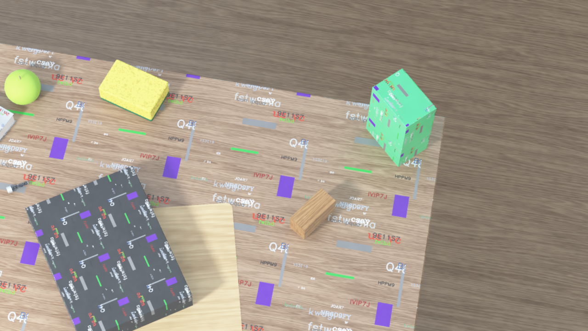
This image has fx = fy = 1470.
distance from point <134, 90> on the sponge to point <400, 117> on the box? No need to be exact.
0.5 meters
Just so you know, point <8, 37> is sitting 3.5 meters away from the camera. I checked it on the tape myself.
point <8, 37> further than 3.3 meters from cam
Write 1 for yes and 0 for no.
1
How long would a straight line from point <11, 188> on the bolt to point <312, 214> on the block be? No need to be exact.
0.5 meters
